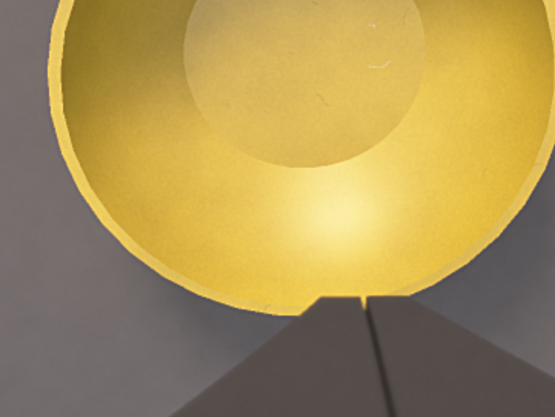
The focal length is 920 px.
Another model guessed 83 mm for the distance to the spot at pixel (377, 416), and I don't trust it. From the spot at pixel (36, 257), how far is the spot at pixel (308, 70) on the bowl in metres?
0.102
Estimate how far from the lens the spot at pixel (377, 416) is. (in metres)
0.093
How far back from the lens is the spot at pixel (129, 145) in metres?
0.241
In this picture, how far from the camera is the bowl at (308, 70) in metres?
0.246
